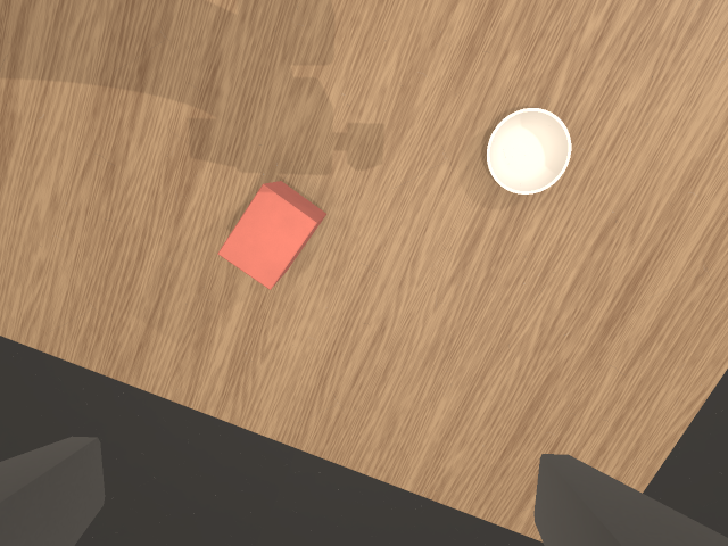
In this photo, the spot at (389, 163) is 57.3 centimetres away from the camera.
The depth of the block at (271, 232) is 50.2 centimetres.
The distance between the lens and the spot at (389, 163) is 57.3 centimetres.
